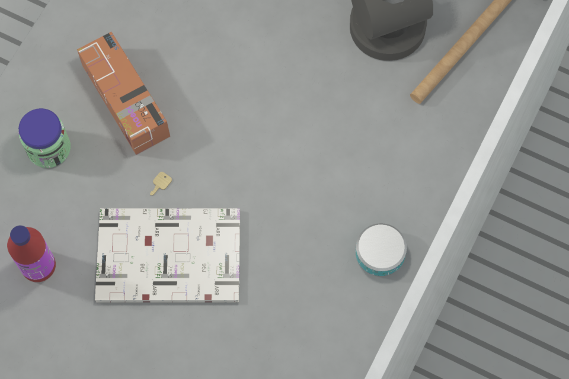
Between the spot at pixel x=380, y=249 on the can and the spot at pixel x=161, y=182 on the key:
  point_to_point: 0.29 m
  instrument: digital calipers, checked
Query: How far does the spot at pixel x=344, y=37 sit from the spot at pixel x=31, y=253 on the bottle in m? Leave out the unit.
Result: 0.5
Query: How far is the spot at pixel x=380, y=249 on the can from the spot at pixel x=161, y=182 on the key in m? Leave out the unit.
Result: 0.29
